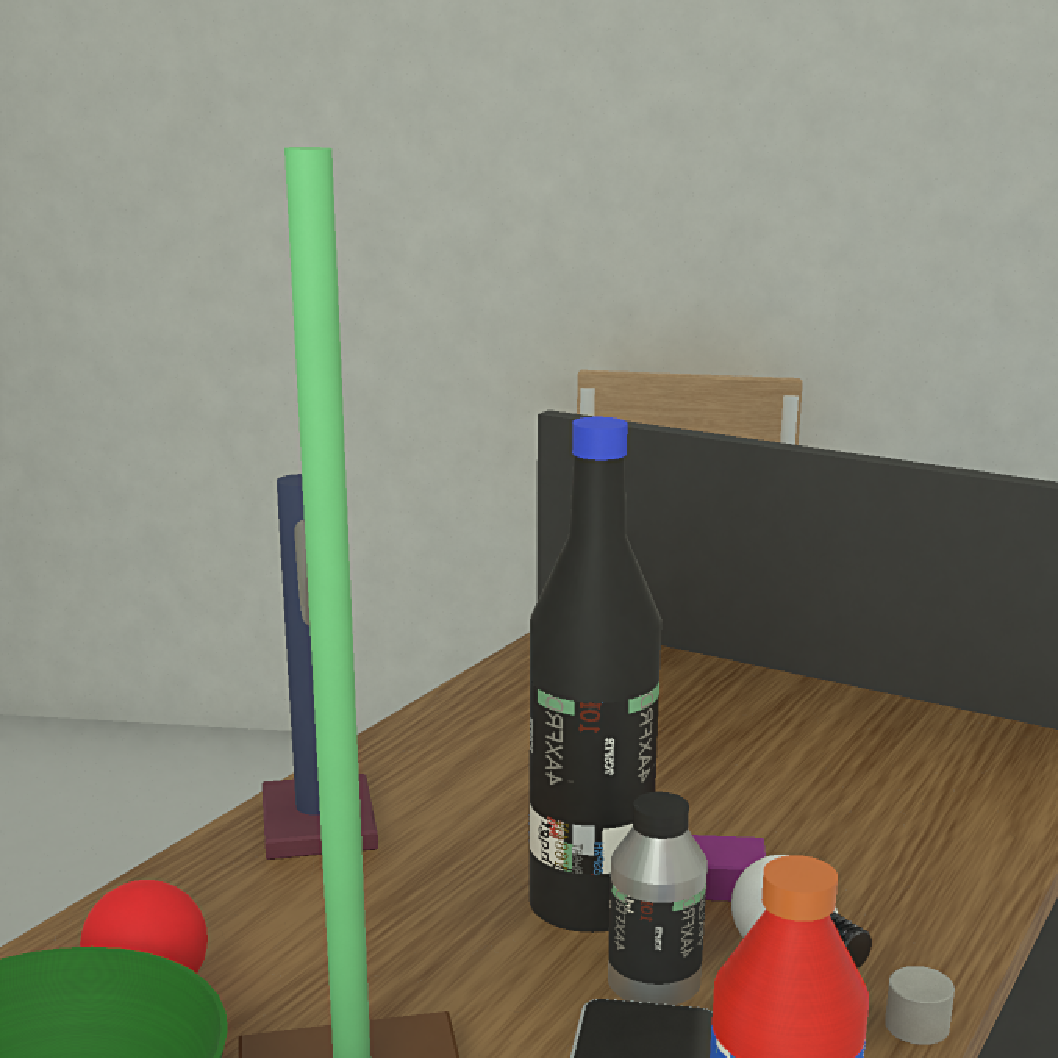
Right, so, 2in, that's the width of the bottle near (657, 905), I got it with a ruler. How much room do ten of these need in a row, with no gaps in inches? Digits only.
20
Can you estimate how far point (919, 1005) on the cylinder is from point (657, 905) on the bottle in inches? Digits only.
5.8
